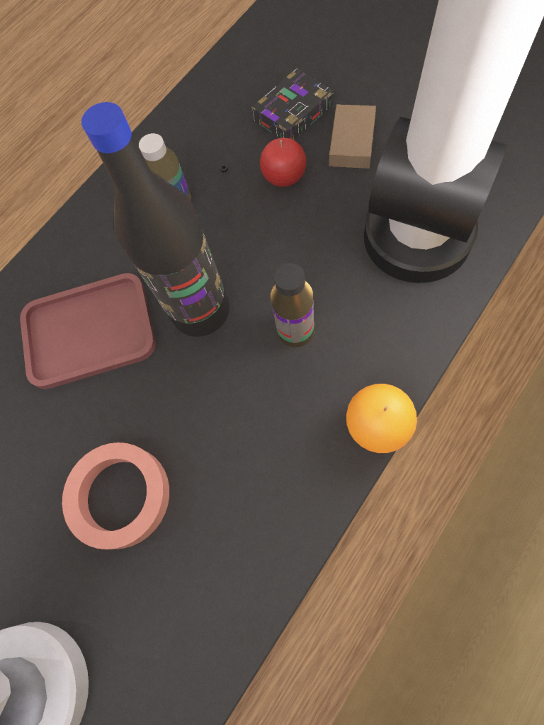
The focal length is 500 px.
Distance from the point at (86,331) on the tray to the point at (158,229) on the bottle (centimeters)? About 25.7 centimeters.
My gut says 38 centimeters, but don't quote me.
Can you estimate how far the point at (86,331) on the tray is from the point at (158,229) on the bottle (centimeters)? About 25.7 centimeters.
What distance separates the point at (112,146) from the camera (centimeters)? About 35.4 centimeters.
